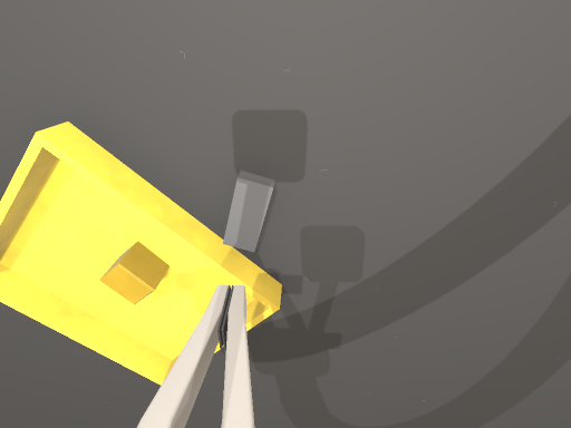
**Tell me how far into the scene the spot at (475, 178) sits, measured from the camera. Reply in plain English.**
About 22 cm.

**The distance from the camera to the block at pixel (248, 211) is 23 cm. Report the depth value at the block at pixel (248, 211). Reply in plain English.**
That's given as 23 cm.

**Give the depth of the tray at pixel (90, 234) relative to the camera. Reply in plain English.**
That's 26.5 cm.

